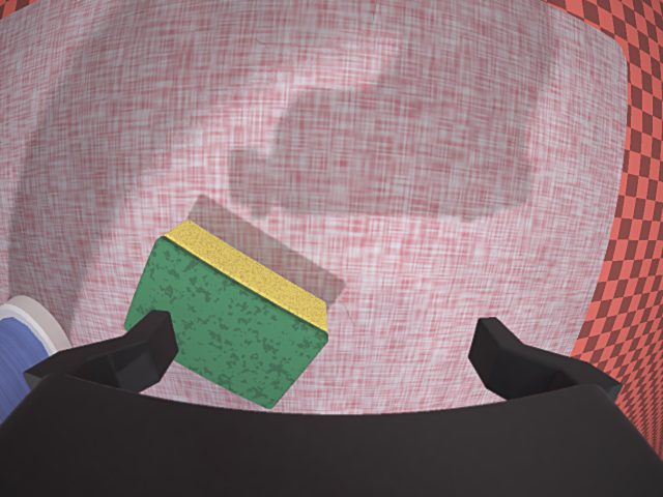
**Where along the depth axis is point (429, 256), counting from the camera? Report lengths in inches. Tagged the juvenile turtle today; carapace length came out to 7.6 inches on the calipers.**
7.3

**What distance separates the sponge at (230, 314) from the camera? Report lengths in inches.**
5.8

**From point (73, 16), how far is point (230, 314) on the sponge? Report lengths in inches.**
8.5

